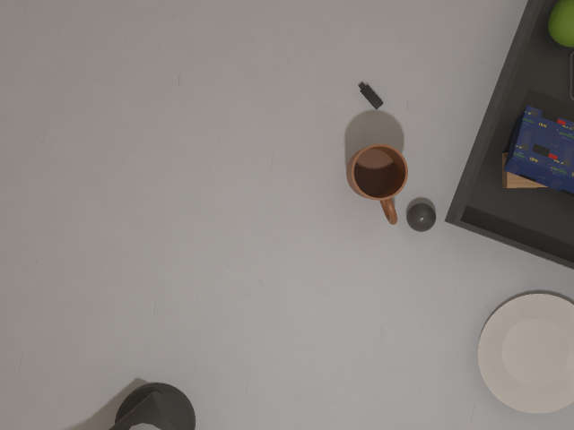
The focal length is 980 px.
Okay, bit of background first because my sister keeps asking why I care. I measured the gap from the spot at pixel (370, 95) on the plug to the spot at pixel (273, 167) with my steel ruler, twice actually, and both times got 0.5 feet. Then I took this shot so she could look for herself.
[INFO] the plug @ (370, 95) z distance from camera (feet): 4
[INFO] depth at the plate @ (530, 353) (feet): 4.1
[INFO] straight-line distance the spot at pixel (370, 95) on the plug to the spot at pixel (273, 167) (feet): 0.5
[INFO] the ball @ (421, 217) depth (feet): 3.9
